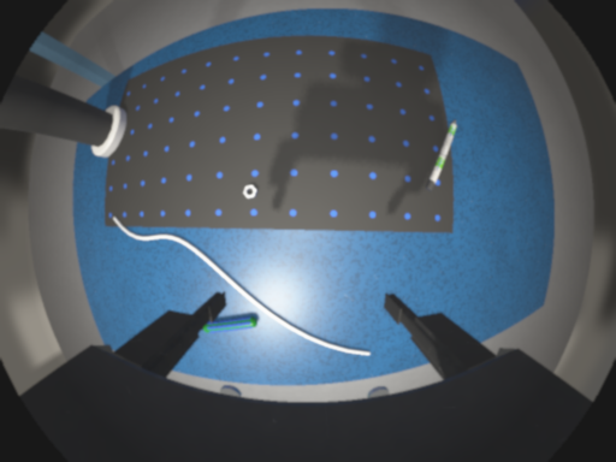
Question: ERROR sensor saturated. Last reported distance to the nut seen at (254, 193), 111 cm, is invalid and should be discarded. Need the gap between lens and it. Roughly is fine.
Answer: 21 cm or so.

